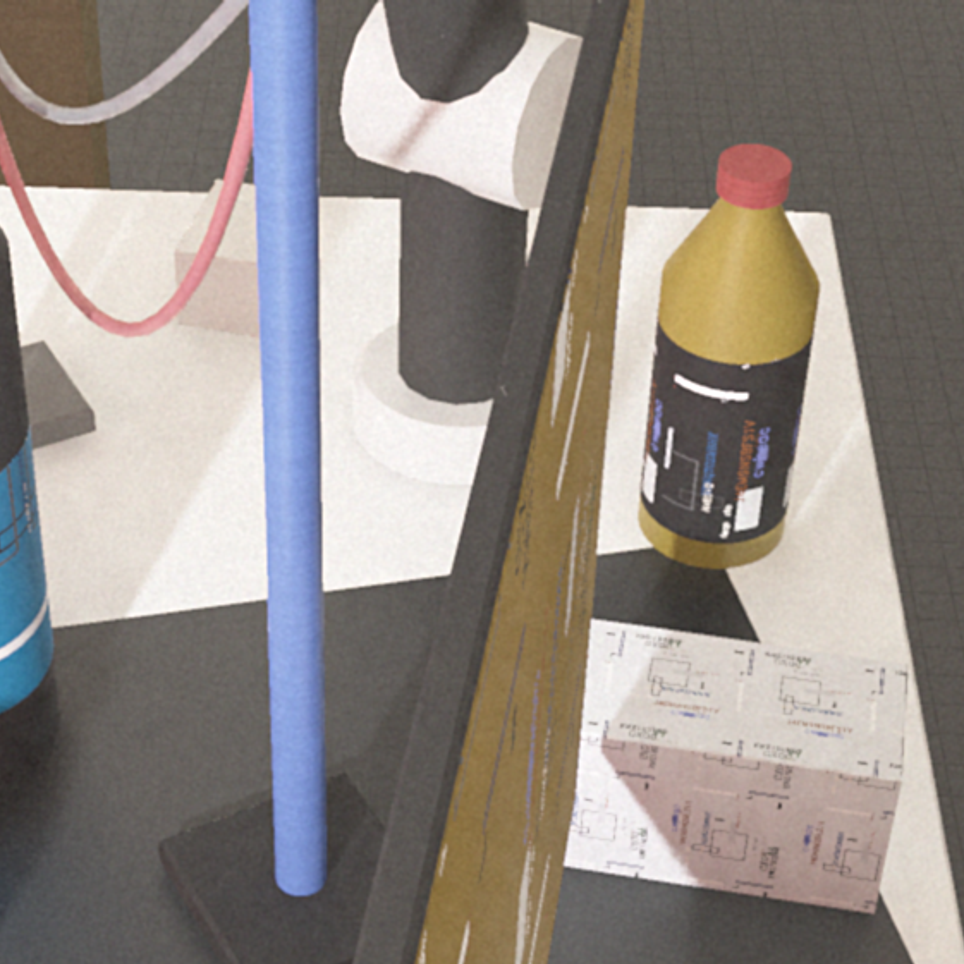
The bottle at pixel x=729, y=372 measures 67 millimeters across.
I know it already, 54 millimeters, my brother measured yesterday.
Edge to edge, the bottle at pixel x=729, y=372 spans 54 millimeters.
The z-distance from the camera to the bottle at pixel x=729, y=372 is 827 millimeters.
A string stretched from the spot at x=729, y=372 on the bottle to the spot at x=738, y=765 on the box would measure 158 millimeters.
